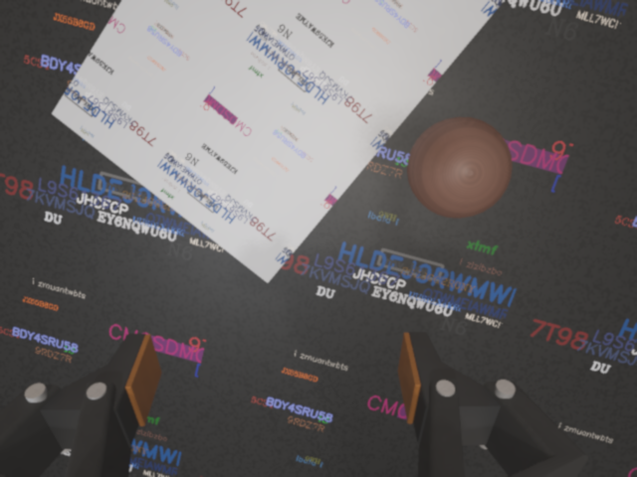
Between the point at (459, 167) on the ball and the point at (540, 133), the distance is 98 millimetres.
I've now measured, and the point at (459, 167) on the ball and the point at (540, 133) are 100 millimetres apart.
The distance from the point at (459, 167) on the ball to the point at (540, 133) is 100 millimetres.
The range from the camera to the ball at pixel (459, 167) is 284 millimetres.
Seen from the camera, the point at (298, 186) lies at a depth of 361 millimetres.
